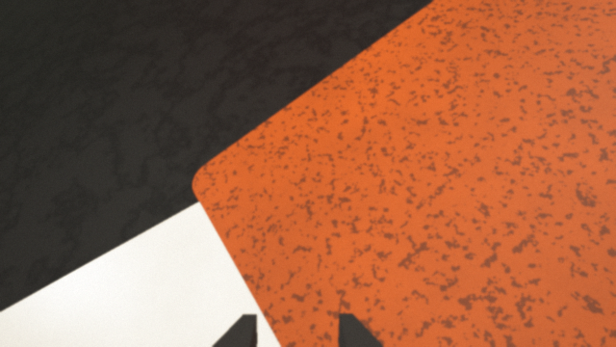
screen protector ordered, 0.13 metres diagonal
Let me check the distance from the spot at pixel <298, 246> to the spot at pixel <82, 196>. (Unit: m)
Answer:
1.375 metres
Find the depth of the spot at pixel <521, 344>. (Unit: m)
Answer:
0.121 metres
